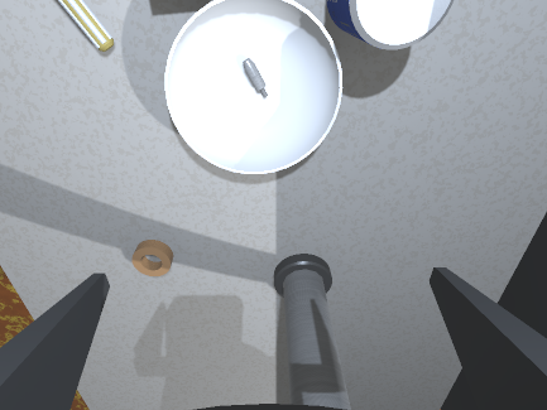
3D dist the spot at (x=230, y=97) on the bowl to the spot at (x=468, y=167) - 309 mm
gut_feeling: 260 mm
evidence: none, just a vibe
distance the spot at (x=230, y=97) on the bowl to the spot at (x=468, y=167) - 309 mm
